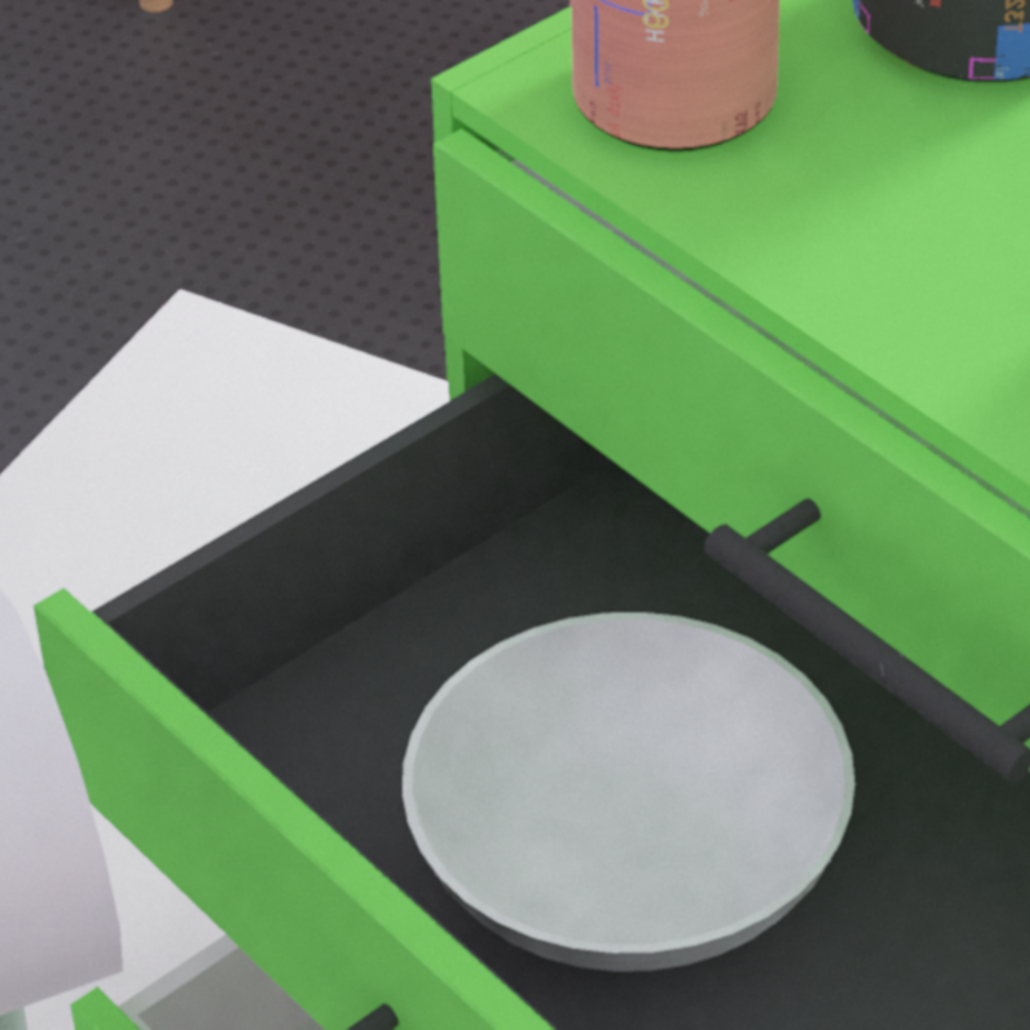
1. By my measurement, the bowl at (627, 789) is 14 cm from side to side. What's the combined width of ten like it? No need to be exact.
140 cm
